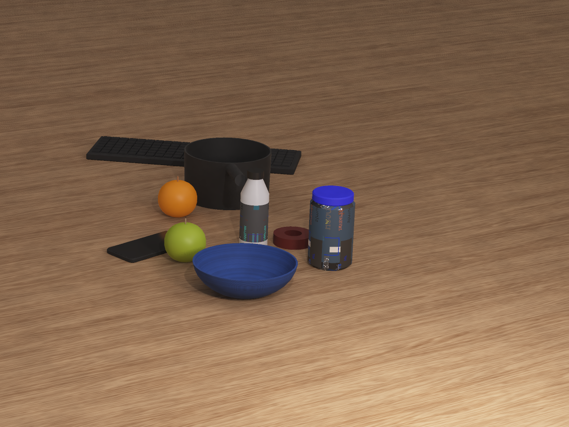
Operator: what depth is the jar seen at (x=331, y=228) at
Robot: 2.86 m
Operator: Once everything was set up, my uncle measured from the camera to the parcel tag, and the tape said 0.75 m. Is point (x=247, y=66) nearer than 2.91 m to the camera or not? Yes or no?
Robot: no
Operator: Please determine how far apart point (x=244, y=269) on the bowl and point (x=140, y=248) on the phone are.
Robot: 0.21 m
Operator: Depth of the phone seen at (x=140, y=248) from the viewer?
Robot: 2.94 m
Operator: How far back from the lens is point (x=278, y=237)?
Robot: 2.99 m
